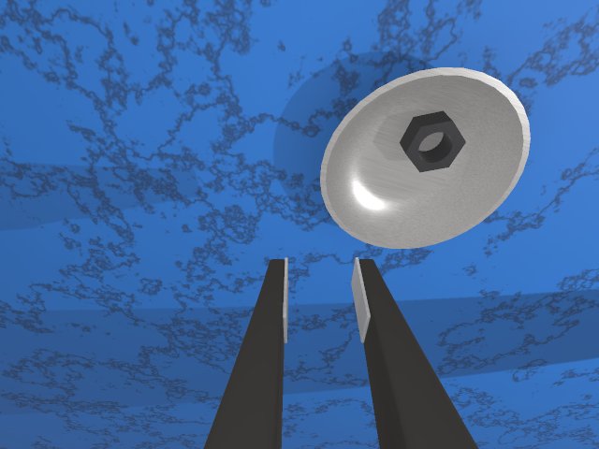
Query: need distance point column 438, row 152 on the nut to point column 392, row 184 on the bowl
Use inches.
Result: approx. 1.2 in
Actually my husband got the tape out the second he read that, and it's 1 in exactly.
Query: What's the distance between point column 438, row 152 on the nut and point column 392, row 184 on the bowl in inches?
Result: 1 in
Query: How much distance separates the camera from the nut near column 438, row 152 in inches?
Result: approx. 5.4 in
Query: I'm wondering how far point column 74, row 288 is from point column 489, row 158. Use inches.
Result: approx. 10 in
